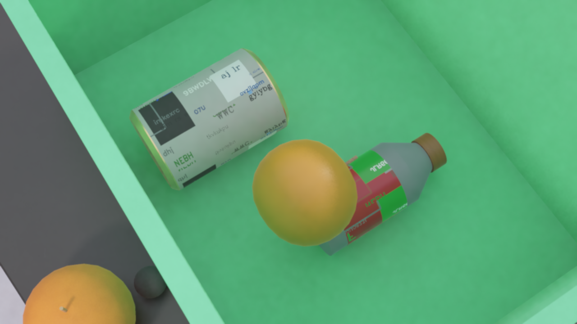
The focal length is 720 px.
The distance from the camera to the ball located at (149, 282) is 555 millimeters.
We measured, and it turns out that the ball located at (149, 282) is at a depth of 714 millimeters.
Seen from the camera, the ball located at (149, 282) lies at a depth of 714 millimeters.
